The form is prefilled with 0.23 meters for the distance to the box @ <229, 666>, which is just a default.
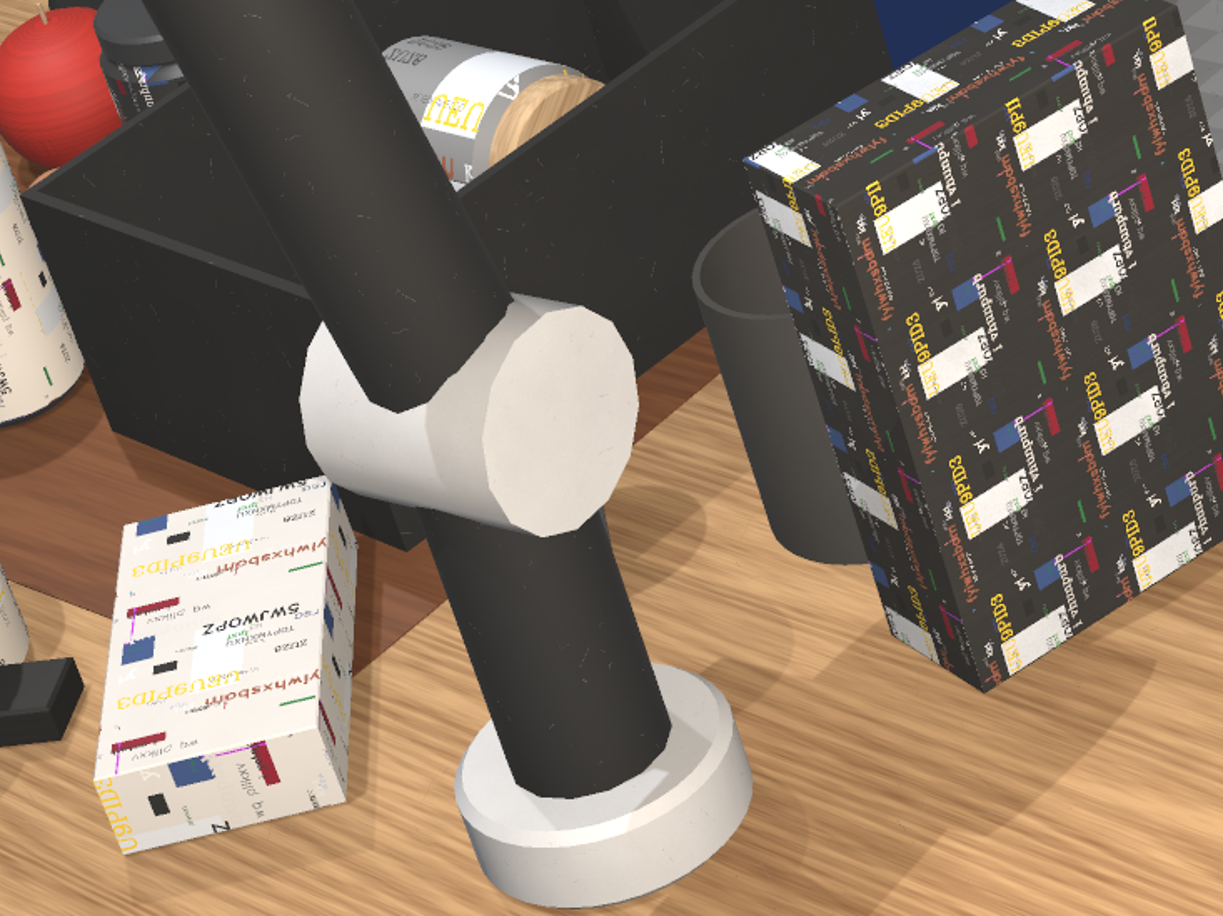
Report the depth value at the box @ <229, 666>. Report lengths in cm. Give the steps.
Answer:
True size ≈ 9.4 cm
Opposite edges: (107, 659), (351, 670)
Size in the image = √((351 − 107)² + (670 − 659)²) = 244 px
Focal length ≈ 5000 px
Distance = focal length × true size / size in the image = 5000 × 9.4 / 244 = 192.6 cm
